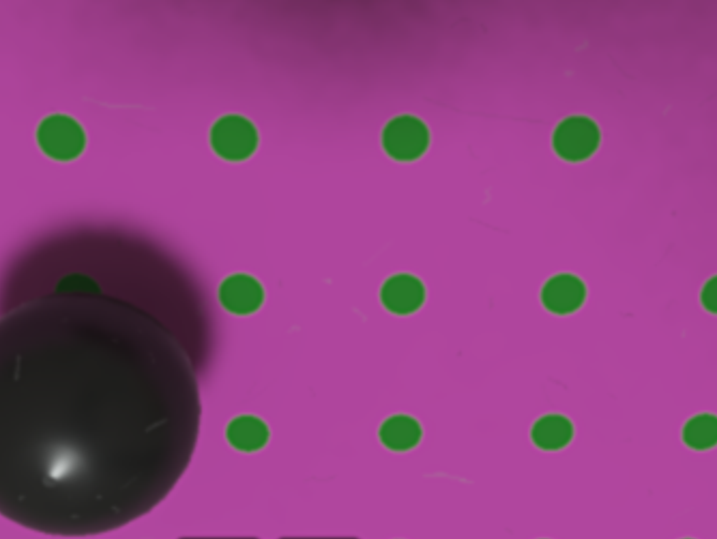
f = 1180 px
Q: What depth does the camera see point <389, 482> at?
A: 24 cm
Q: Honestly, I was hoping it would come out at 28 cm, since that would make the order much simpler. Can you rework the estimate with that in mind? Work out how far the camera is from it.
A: 24 cm
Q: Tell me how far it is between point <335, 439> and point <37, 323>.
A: 7 cm
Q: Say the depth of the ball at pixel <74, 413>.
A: 19 cm
